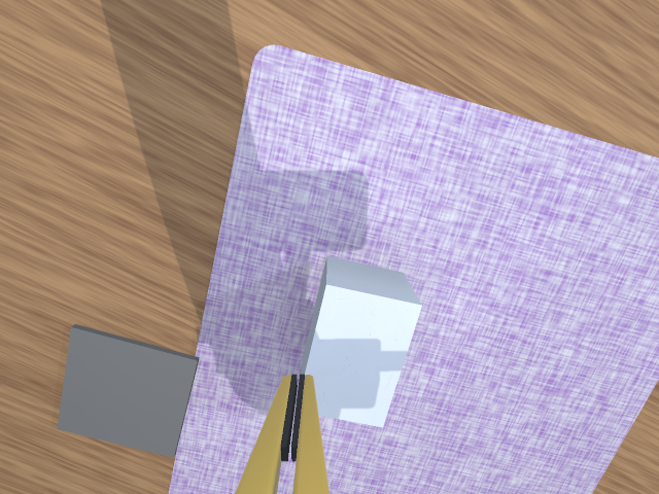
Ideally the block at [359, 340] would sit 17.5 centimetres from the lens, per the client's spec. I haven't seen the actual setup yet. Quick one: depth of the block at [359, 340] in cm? 19.3 centimetres.
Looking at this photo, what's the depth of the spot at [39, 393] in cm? 26.2 centimetres.
